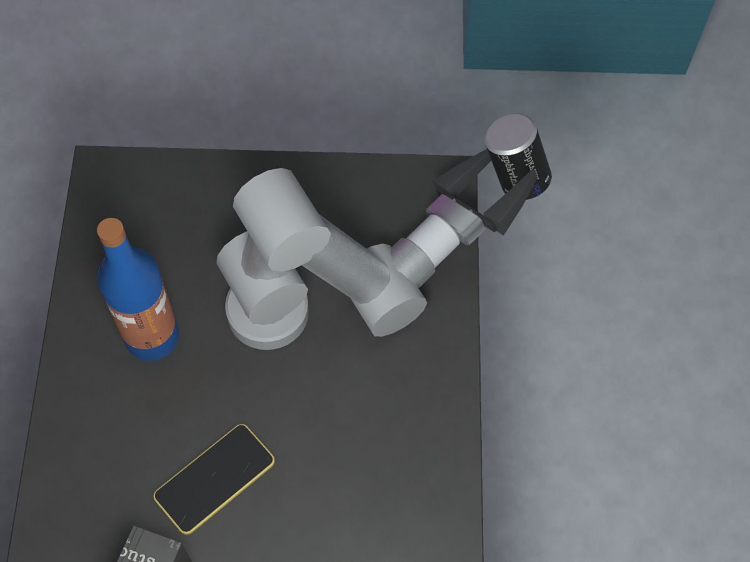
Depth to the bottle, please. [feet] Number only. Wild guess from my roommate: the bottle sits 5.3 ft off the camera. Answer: 4.8
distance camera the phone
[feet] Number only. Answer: 5
